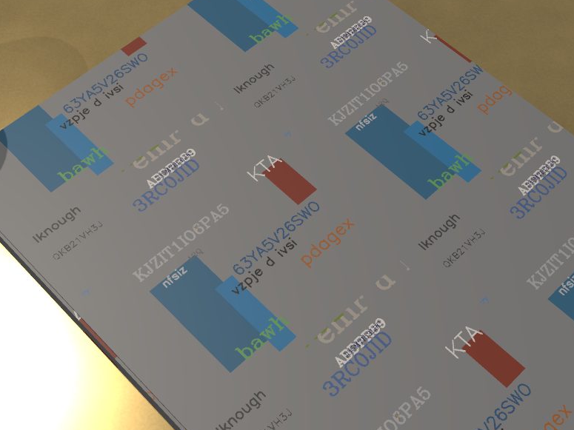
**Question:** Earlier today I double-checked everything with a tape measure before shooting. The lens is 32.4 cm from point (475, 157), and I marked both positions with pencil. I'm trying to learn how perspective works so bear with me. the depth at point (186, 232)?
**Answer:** about 30.7 cm

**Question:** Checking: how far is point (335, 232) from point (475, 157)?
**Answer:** about 5.6 cm

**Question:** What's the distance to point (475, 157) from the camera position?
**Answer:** 32.4 cm

